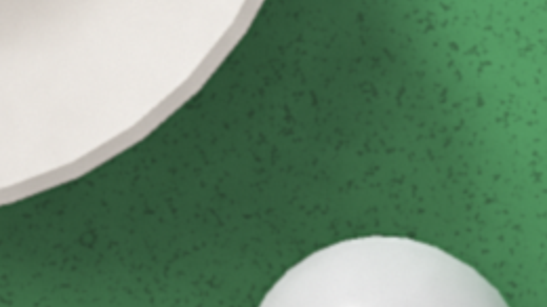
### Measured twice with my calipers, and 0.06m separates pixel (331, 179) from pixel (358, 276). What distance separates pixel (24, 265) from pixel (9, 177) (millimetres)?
Approximately 59 mm.

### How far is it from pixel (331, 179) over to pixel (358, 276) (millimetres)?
60 mm.

